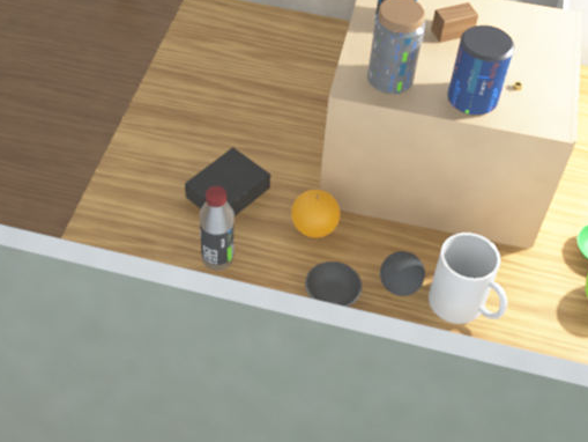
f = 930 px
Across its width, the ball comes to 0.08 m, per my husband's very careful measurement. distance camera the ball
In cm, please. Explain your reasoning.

True span = 8.0 cm (as stated)
Opposite edges: (380, 273), (424, 273)
Span in the image = 424 - 380 = 44 px
Distance from the camera = focal length · true span / span in the image = 930 · 8.0 / 44 = 169.1 cm
